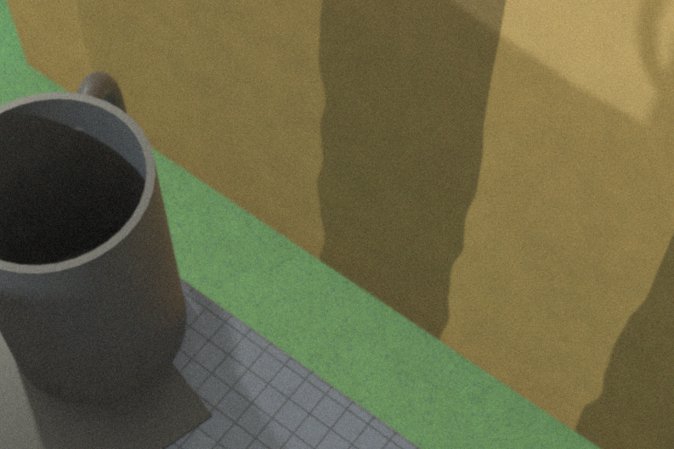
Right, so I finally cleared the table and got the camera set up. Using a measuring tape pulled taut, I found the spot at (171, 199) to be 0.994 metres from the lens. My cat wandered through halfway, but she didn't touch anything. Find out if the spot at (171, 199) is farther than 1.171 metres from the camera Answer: no
